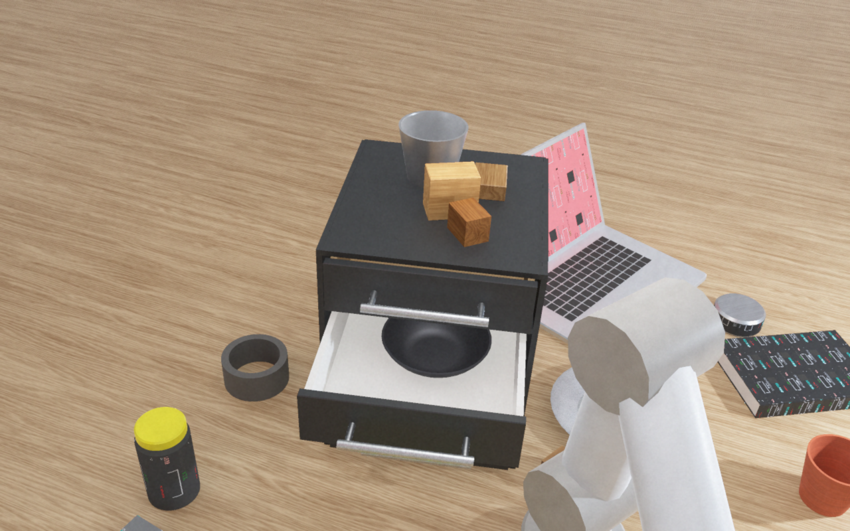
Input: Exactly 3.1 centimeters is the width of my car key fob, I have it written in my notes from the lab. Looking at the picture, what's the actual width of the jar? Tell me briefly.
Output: roughly 6.4 centimeters
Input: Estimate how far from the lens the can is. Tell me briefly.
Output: 135.2 centimeters.
